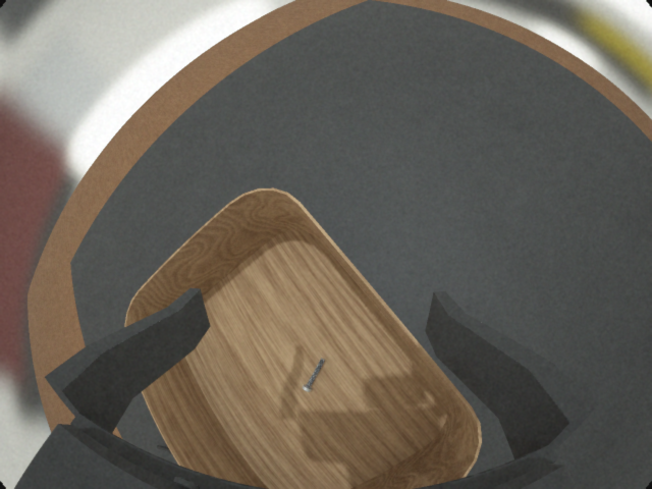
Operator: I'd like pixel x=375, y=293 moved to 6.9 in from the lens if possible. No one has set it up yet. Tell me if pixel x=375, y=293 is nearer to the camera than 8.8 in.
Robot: Yes.
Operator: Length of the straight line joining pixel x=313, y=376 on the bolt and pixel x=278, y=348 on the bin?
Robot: Roughly 1.8 in.
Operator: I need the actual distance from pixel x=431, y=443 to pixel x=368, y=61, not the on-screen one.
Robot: Roughly 22.3 in.
